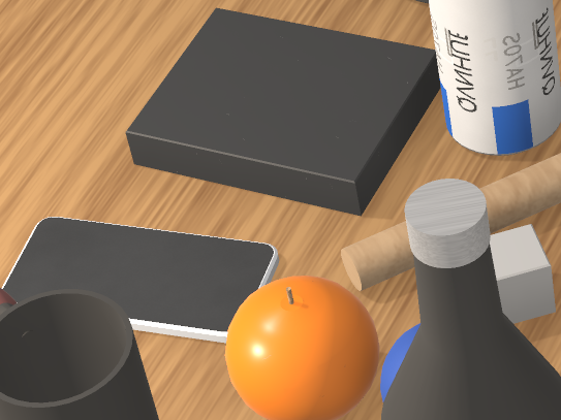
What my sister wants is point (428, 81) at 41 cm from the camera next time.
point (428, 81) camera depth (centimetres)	135
